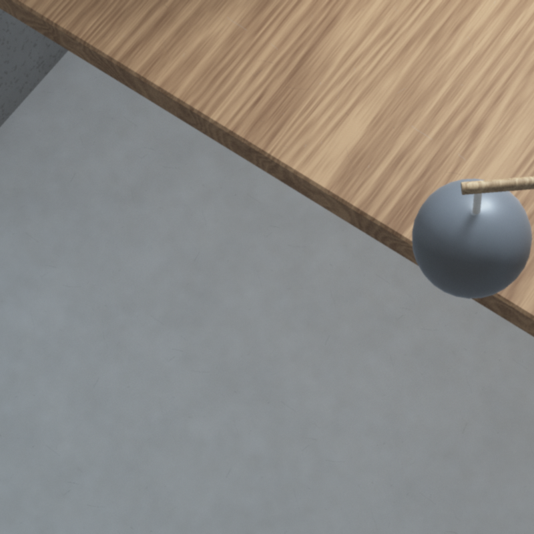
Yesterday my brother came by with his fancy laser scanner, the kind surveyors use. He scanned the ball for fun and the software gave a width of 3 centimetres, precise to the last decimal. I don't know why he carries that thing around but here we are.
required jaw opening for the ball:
3 centimetres
